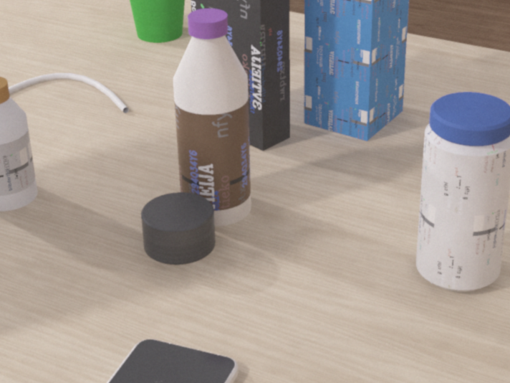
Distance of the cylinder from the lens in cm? 79.2 cm
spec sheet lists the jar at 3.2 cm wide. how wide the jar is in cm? 3.2 cm
